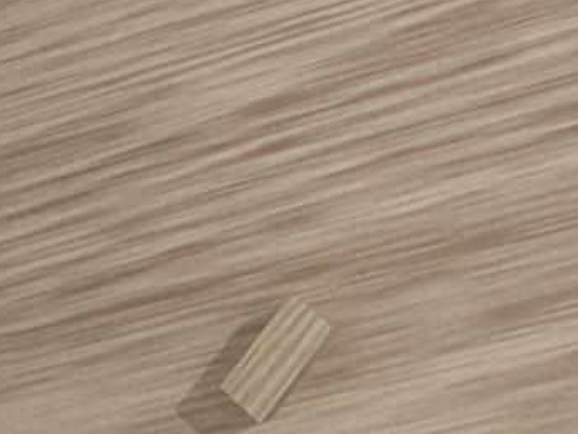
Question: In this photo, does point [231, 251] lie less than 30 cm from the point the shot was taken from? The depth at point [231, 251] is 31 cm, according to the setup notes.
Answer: no

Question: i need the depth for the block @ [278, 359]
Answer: 26 cm

